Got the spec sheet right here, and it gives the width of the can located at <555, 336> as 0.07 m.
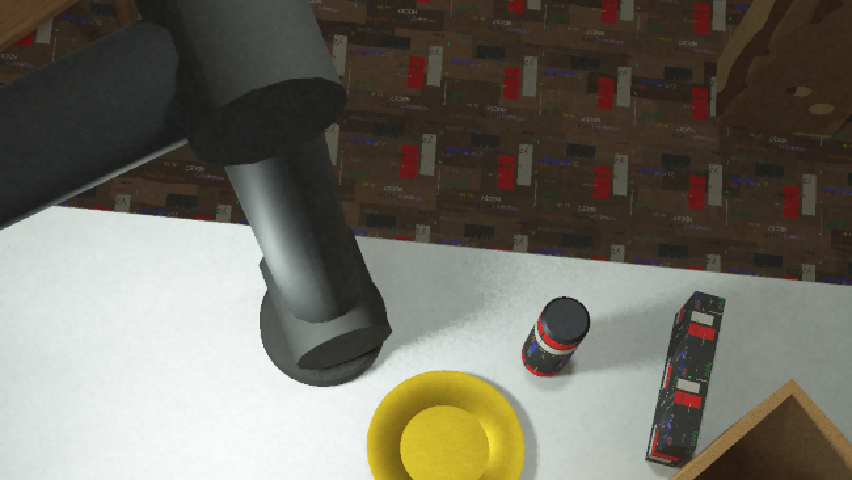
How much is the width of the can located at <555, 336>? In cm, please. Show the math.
True span = 7.0 cm (your figure)
No estimate is needed, so the answer is 7.0 cm.
